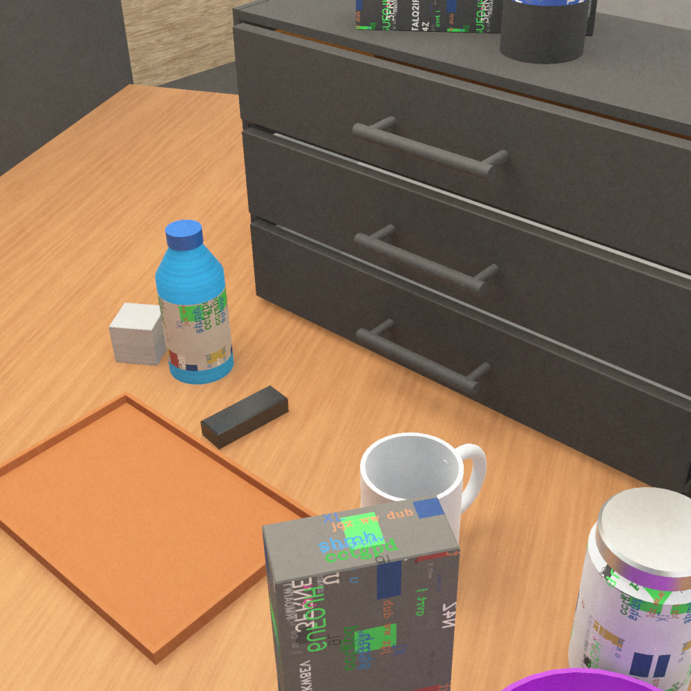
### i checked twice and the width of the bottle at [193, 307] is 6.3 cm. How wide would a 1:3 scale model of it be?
2.1 cm

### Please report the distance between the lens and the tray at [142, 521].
78.8 cm

